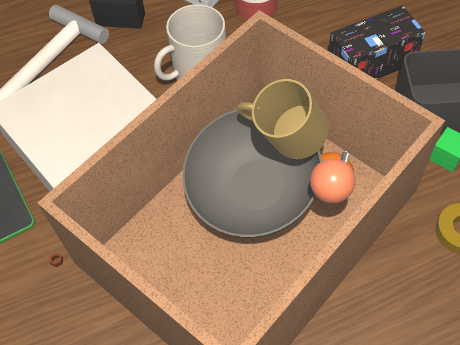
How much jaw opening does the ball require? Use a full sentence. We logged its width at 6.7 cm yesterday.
The ball has a width of 6.7 cm.
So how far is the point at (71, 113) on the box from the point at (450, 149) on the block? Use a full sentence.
Between the point at (71, 113) on the box and the point at (450, 149) on the block, the distance is 67.4 cm.
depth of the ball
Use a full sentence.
The ball sits 95.2 cm from the camera.
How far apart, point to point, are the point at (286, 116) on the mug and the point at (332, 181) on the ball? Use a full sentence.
As the crow flies, the point at (286, 116) on the mug to the point at (332, 181) on the ball is 17.9 cm.
